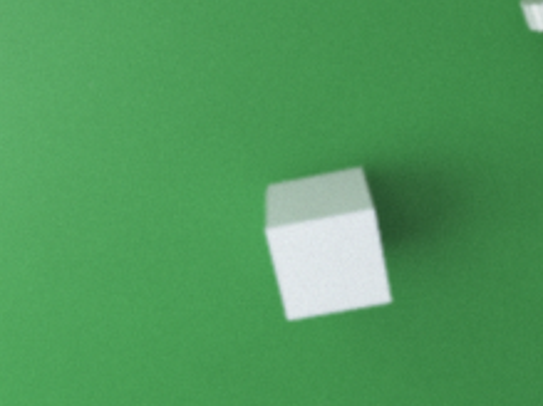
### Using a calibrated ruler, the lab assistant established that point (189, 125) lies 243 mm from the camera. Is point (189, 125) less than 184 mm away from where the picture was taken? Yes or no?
no

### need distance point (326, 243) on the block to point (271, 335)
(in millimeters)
I get 71 mm.

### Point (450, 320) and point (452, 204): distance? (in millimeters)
50 mm

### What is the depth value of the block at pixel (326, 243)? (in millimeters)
The camera is 224 mm from the block at pixel (326, 243).

